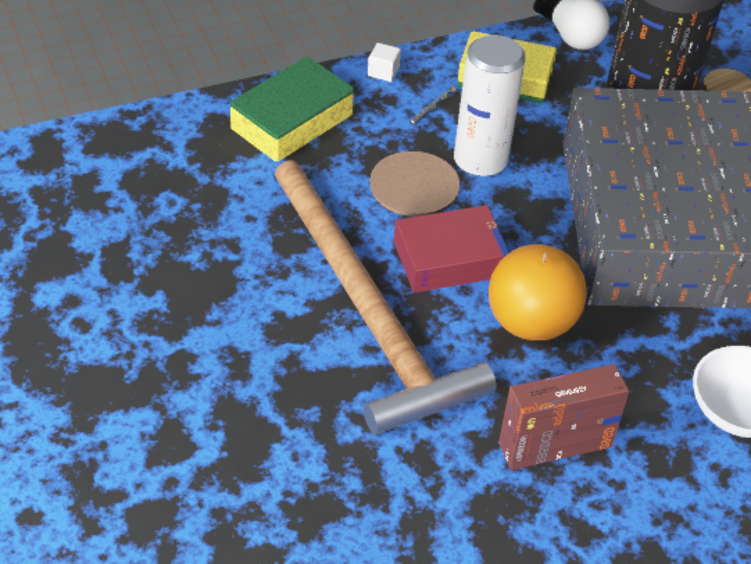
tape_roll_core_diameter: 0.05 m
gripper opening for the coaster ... 0.08 m.
